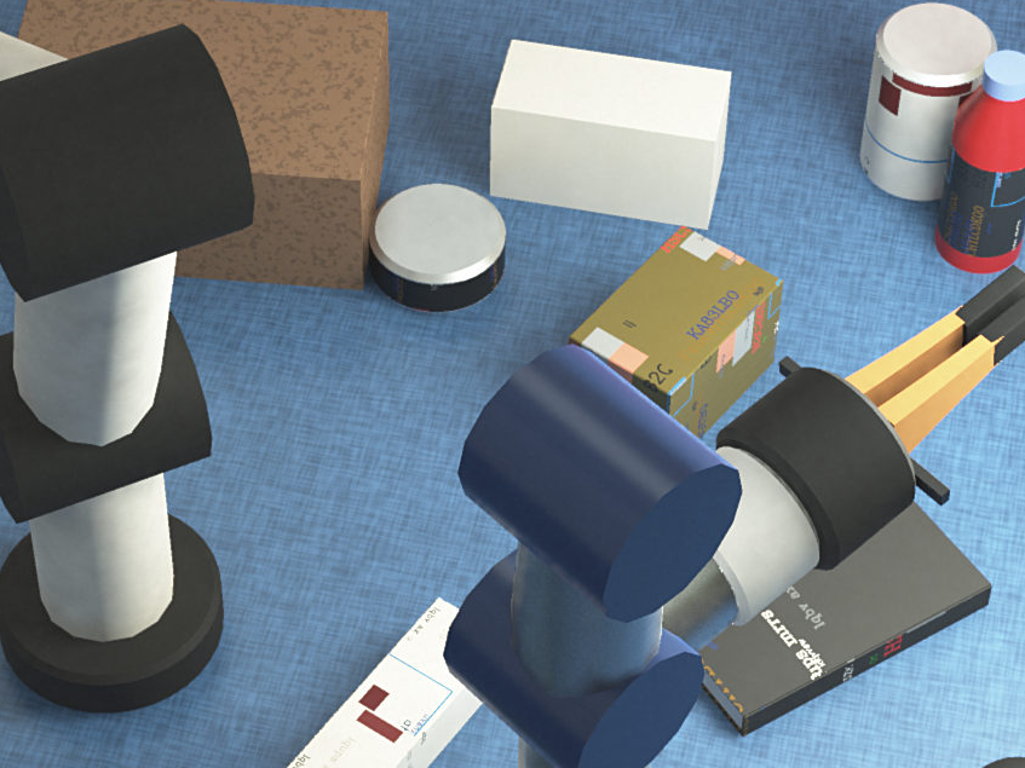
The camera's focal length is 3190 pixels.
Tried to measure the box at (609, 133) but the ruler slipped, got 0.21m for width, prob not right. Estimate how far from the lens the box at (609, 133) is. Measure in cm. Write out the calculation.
Real size ≈ 9.9 cm
Edges: (595, 210), (618, 56)
Size in the image = sqrt((618 - 595)^2 + (210 - 56)^2) = 156 px
Depth = focal length * real size / size in the image = 3190 * 9.9 / 156 = 202.4 cm
